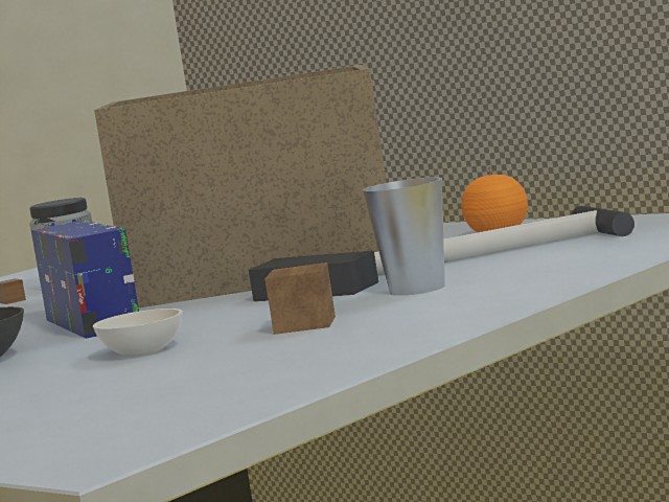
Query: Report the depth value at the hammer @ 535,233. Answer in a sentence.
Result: The hammer @ 535,233 sits 185 cm from the camera.
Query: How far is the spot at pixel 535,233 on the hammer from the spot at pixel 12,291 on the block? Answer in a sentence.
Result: Taking depth into account, the spot at pixel 535,233 on the hammer and the spot at pixel 12,291 on the block are 64 cm apart.
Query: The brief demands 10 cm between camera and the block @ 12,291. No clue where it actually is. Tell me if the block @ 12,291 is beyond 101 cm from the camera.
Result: yep
